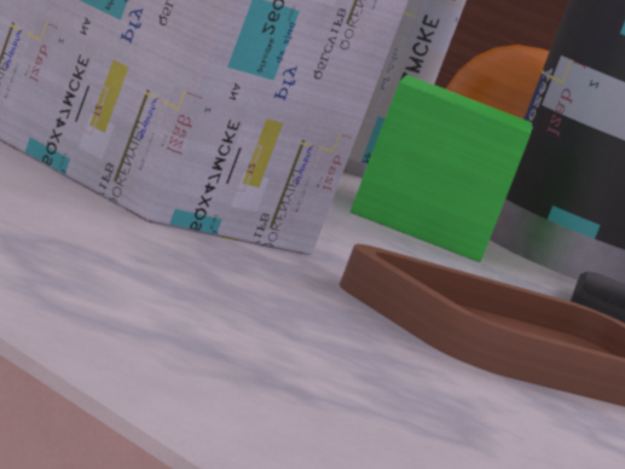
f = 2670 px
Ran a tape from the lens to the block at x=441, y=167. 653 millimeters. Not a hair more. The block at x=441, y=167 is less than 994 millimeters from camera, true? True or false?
True

